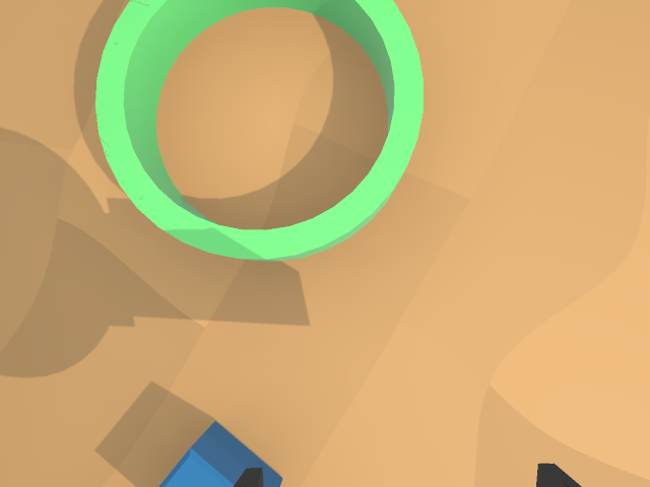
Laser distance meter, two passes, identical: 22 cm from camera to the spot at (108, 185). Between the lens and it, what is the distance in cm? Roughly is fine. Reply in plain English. I'll go with the given 22 cm.
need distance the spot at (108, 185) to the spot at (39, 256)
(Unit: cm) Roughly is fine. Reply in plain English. It comes to 4 cm.
